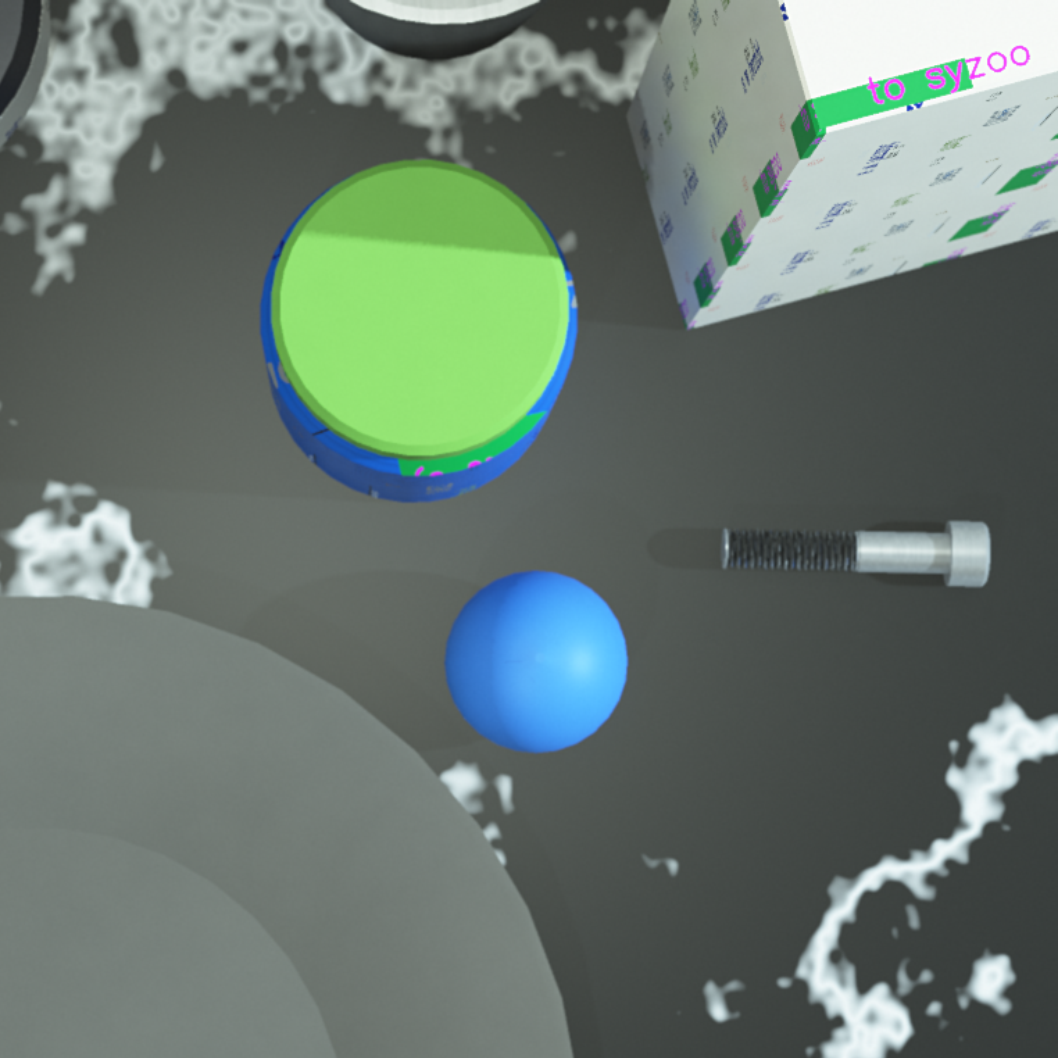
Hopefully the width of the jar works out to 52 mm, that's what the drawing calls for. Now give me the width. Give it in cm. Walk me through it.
Depth: about 84.9 cm
Opposite edges: (265, 358), (575, 302)
Apparent size = sqrt((575 - 265)^2 + (358 - 302)^2) = 315 px
Focal length: about 3870 px
Physical size = depth * apparent size / focal length = 84.9 * 315 / 3870 = 6.9 cm
